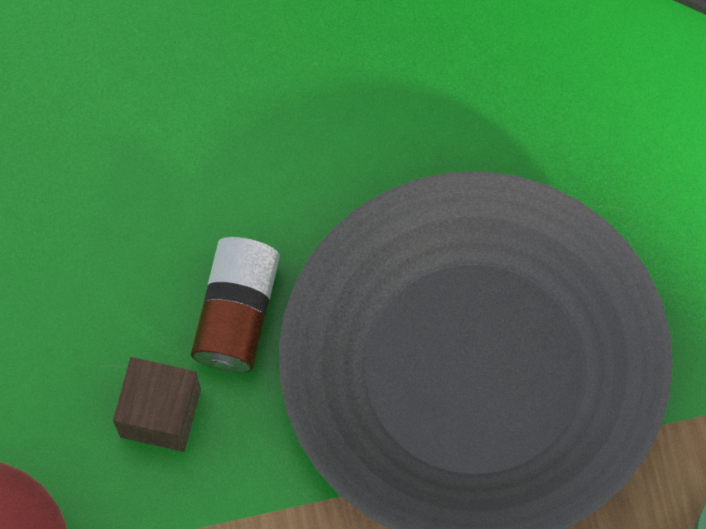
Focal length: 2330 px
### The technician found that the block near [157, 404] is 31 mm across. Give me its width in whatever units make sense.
31 mm

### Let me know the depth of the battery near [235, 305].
931 mm

